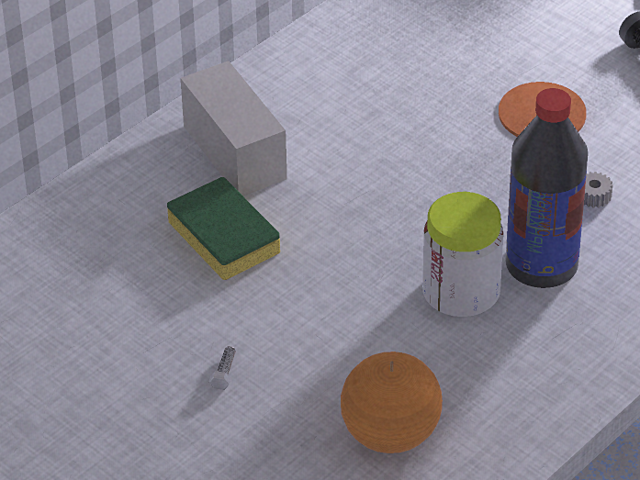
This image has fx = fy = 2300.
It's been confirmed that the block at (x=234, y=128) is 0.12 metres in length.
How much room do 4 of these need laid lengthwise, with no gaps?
0.48 metres

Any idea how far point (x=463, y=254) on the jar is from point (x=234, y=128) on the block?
about 0.25 metres

